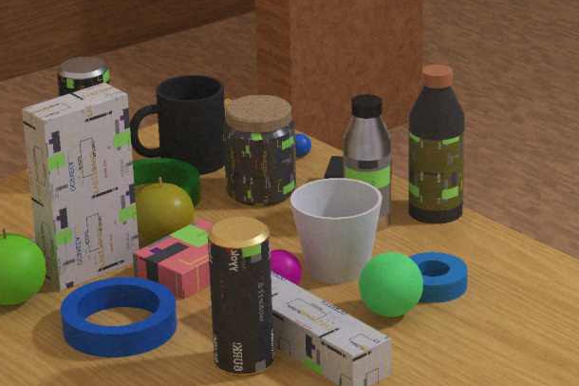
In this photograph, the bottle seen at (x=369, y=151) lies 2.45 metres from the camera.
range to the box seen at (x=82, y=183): 2.34 metres
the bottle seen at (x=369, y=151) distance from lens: 2.45 metres
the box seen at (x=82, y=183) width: 0.14 metres
